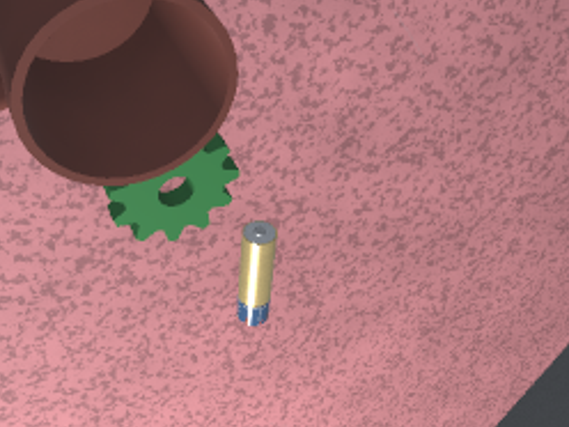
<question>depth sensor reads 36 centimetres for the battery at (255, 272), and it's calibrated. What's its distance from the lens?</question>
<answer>The depth is 36 centimetres.</answer>
